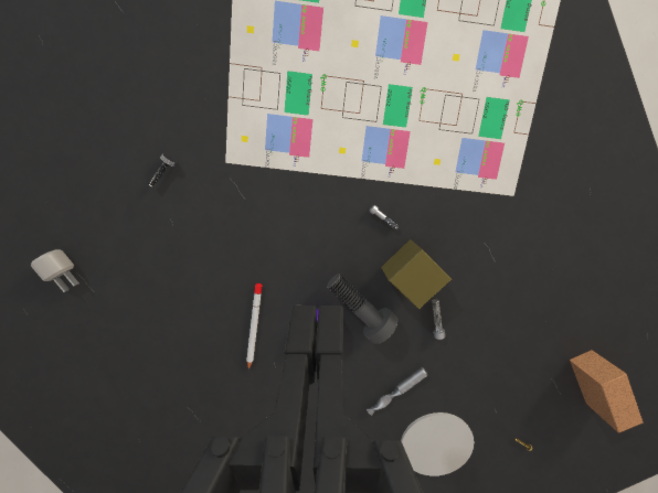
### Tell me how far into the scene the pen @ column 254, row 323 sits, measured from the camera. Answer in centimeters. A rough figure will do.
about 36cm

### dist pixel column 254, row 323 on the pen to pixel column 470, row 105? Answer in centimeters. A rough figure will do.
about 32cm

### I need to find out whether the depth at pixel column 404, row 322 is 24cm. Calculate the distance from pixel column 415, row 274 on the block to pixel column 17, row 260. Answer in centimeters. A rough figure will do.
about 41cm

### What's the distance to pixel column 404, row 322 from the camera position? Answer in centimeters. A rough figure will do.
about 37cm

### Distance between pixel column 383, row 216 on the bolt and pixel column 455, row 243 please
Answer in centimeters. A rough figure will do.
about 9cm

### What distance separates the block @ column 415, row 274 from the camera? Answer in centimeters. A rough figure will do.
about 31cm

